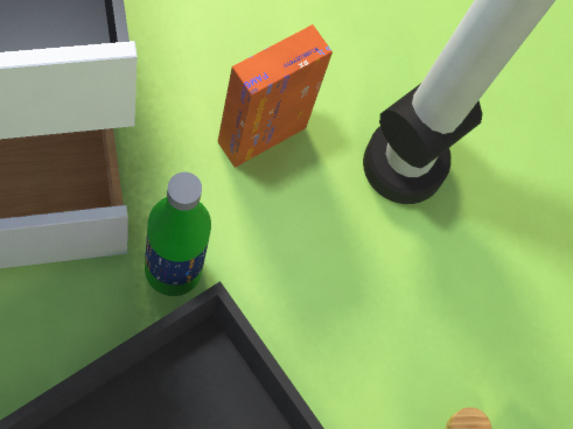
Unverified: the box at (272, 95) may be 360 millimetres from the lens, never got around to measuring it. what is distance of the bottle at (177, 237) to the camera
1122 millimetres
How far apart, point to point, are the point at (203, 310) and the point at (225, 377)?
76 millimetres
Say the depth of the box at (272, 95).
1195 millimetres
